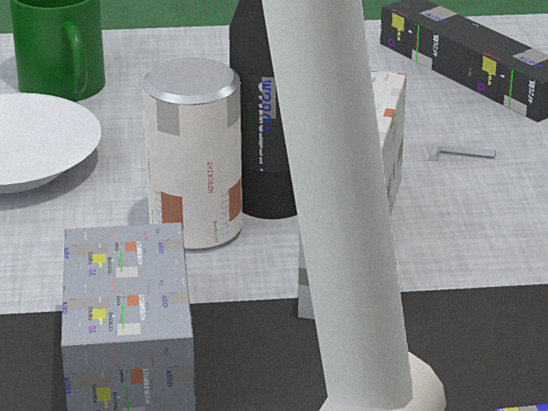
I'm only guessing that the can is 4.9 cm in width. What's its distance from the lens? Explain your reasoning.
Real size: about 6.5 cm
Opposite edges: (146, 154), (241, 153)
Apparent size = sqrt((241 - 146)^2 + (154 - 153)^2) = 95 px
Focal length: about 1450 px
Depth = focal length * real size / apparent size = 1450 * 6.5 / 95 = 99.2 cm
